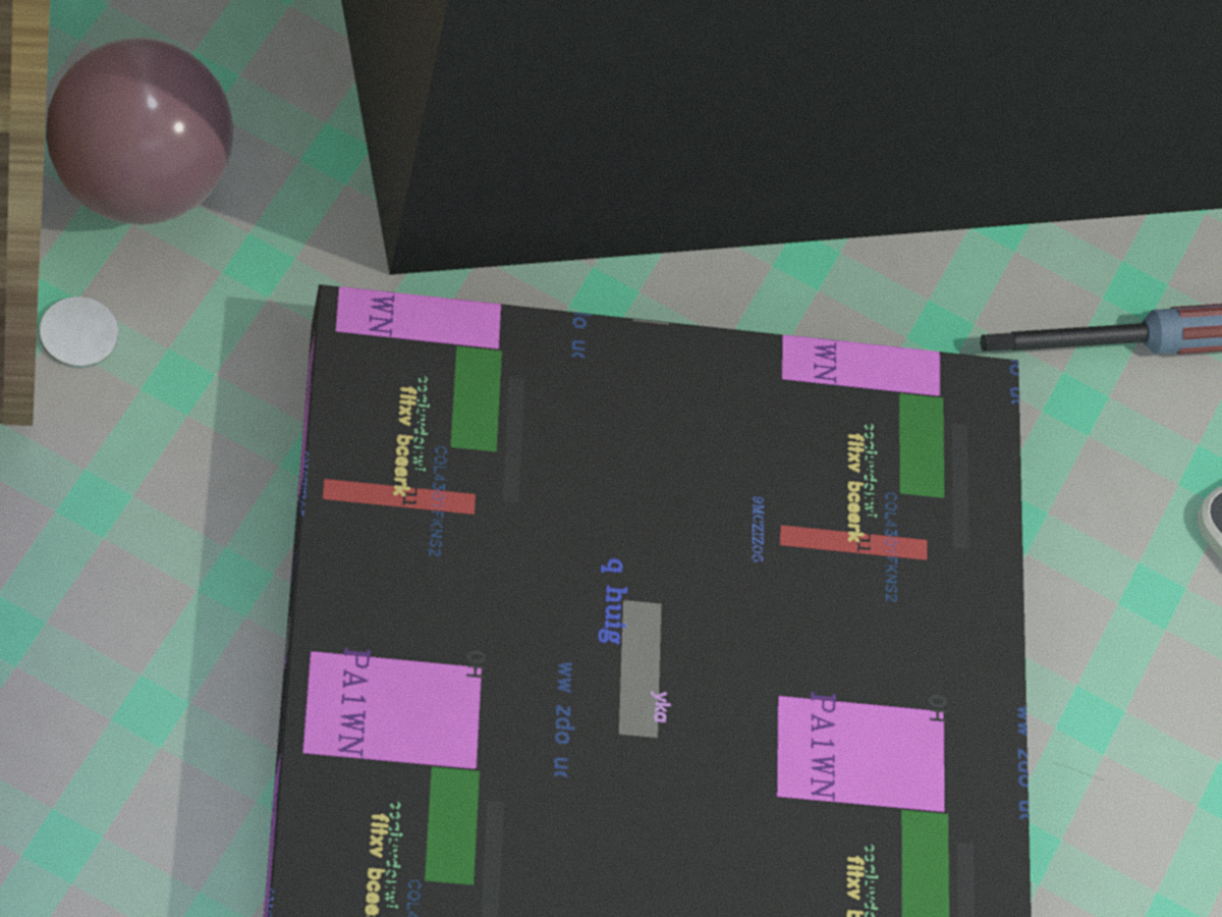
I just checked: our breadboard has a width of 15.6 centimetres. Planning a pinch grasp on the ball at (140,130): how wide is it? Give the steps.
Distance from the camera ≈ 107.9 cm
Edges: (57, 172), (222, 89)
Span in pixels = √((222 − 57)² + (172 − 89)²) = 185 px
Focal length ≈ 3580 px
Physical span = distance from the camera × span in pixels ÷ focal length = 107.9 × 185 ÷ 3580 = 5.6 cm
